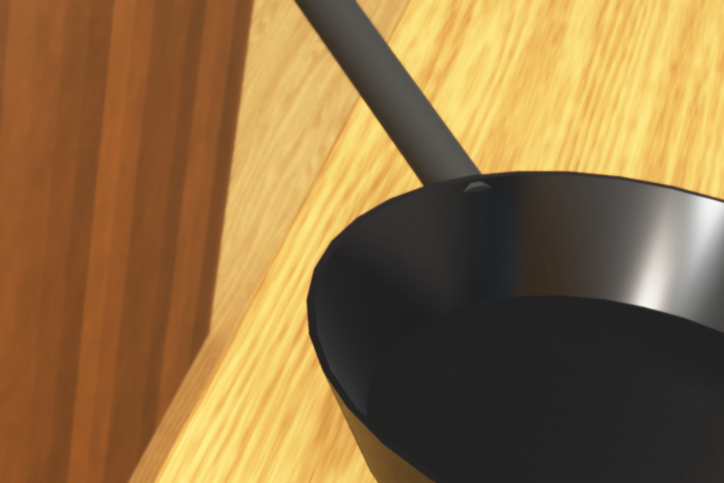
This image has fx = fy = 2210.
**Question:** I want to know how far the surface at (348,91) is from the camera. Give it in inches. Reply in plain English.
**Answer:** Looks like 115.6 inches.

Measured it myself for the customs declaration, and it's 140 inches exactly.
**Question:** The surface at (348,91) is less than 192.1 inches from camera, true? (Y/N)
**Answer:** Y

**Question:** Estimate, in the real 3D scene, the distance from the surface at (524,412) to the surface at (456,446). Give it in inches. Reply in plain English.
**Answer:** I get 1.7 inches.

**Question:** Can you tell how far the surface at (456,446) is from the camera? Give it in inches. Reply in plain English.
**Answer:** It's 36.9 inches away.

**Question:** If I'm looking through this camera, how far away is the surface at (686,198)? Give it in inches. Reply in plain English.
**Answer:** That's 41.4 inches.

